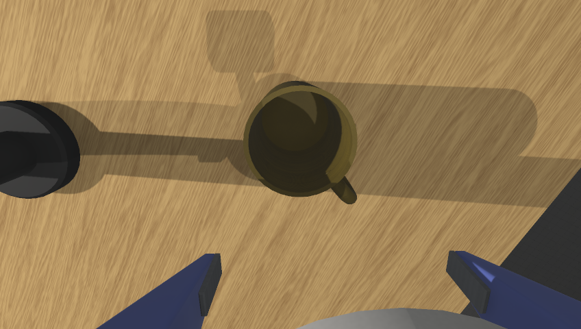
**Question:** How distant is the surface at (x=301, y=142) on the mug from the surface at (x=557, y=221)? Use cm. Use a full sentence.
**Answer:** In the real scene, the surface at (x=301, y=142) on the mug and the surface at (x=557, y=221) are separated by 153.5cm, point to point.

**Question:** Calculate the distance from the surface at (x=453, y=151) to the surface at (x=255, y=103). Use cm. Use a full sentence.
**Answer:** The segment joining the surface at (x=453, y=151) and the surface at (x=255, y=103) has a length of 19.9cm.

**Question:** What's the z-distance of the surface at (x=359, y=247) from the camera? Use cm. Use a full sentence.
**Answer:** In camera coordinates, the surface at (x=359, y=247) has a depth of 31.4cm.

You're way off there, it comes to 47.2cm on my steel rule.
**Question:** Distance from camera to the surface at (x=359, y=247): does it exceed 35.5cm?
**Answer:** yes

